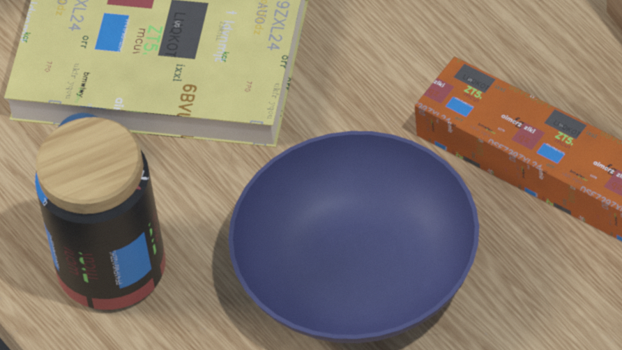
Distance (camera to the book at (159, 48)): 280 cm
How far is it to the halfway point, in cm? 140 cm.
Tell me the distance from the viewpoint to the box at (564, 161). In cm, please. 269 cm.
